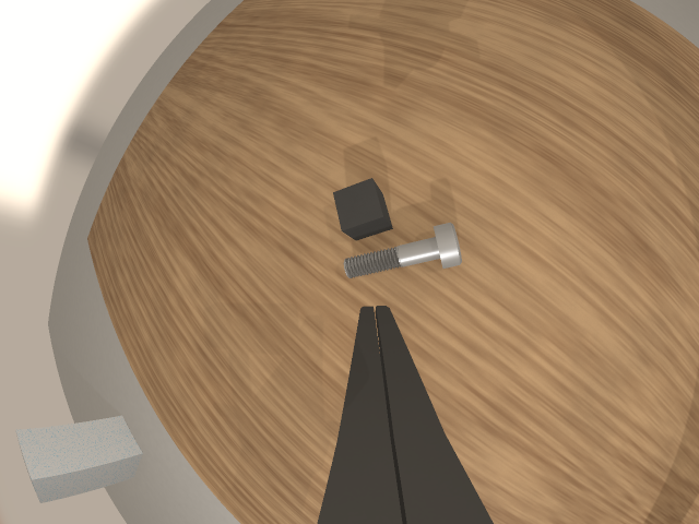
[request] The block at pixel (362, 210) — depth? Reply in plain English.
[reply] The depth at the block at pixel (362, 210) is 19.9cm.
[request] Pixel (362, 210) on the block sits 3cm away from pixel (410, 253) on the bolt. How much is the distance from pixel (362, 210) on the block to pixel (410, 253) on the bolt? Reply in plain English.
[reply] The segment joining pixel (362, 210) on the block and pixel (410, 253) on the bolt has a length of 3cm.
